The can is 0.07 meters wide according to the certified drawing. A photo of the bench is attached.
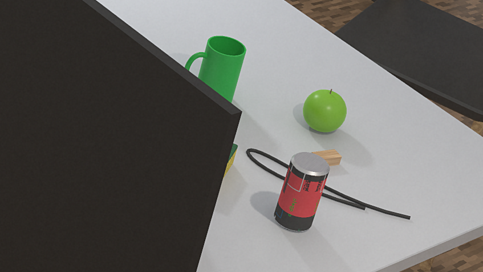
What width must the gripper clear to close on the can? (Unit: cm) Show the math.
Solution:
Physical size = 7.0 cm, as given
Answer: 7.0 cm
